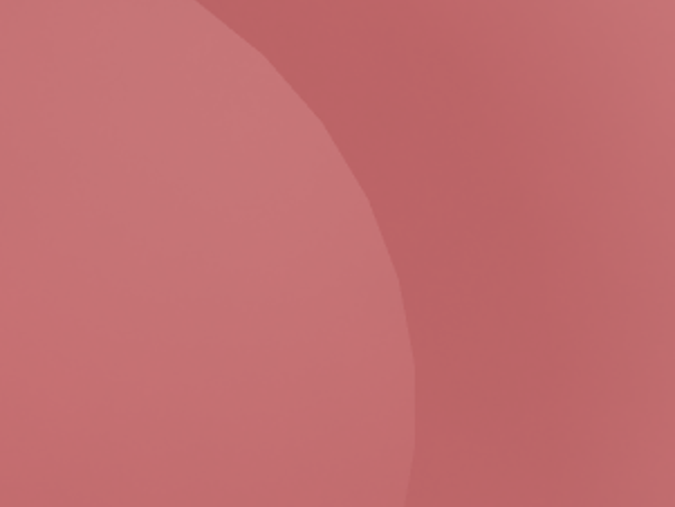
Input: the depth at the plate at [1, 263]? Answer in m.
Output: It's roughly 0.213 m from the lens.
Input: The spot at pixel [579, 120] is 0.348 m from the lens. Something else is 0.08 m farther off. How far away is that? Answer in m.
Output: Going by the figure you gave, it's 0.428 m.
